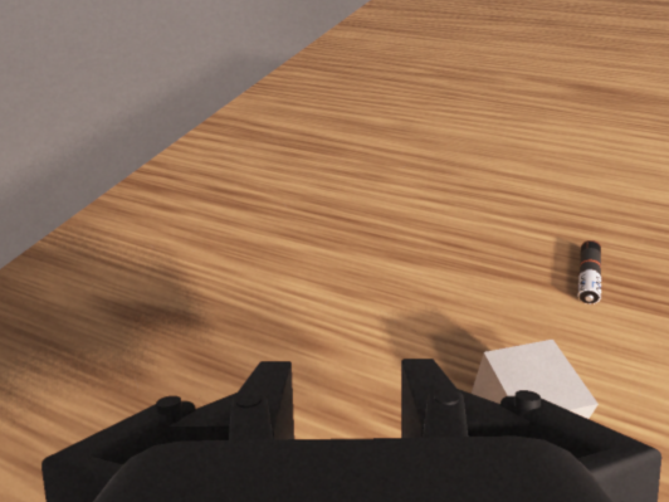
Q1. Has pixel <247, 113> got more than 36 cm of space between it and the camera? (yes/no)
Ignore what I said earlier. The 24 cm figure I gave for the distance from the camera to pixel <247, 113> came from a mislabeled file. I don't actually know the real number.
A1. Yes

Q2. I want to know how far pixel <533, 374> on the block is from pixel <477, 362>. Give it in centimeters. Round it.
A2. 4 cm

